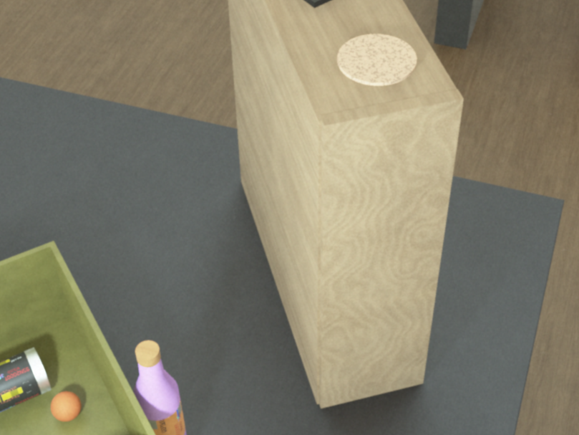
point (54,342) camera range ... 155 cm.
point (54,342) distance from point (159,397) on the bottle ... 32 cm.
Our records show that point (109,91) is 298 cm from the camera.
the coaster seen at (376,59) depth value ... 103 cm.
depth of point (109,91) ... 298 cm.
